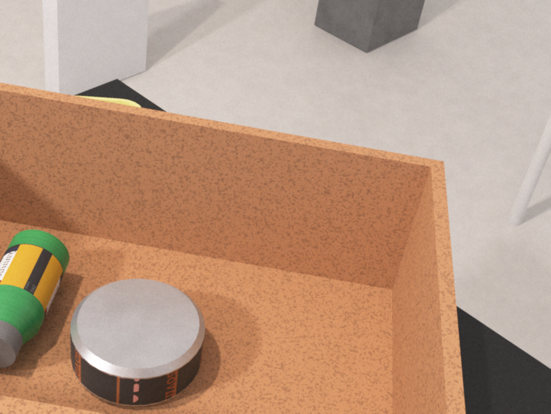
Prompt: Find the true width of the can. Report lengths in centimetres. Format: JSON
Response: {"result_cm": 8.2}

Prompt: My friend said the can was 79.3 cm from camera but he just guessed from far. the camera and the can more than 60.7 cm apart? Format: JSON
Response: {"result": false}

